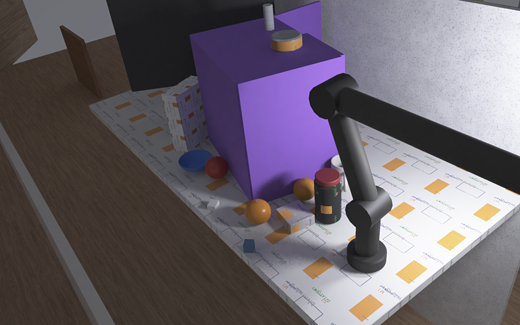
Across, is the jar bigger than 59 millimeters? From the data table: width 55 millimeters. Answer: no
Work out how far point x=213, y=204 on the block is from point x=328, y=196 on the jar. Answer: roughly 283 millimeters
